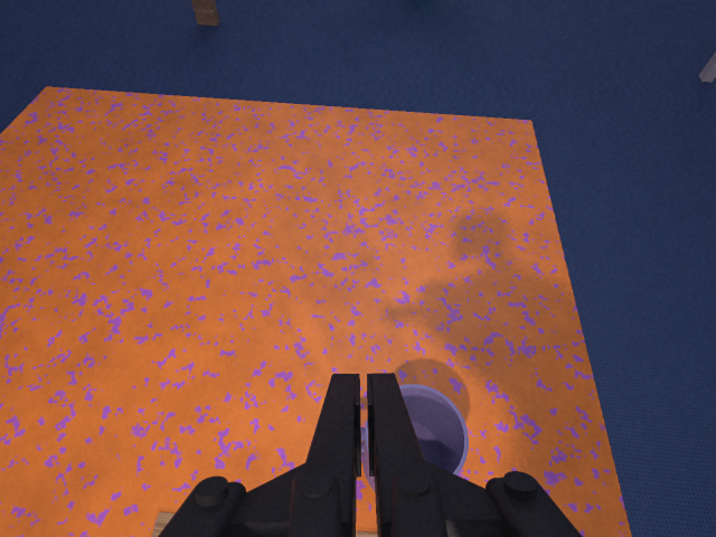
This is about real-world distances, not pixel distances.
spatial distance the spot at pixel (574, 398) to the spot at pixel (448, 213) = 10.4 in
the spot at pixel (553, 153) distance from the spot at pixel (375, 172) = 48.6 in
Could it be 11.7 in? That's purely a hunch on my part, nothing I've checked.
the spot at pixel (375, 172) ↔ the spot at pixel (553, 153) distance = 48.6 in
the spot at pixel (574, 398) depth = 16.1 in
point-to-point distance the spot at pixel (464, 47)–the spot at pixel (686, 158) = 42.3 in
